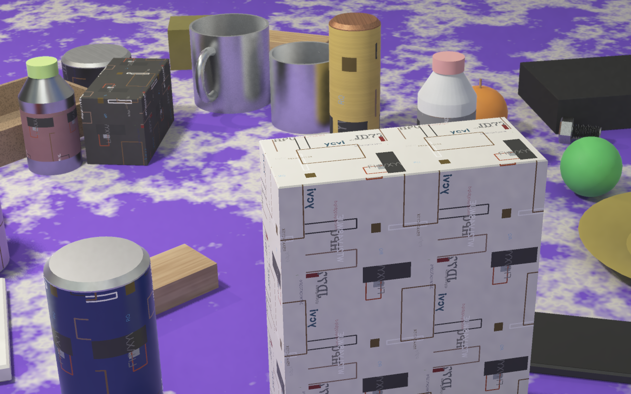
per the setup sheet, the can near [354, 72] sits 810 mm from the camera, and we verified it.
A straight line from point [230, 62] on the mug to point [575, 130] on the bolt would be 289 mm long.
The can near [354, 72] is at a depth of 810 mm.
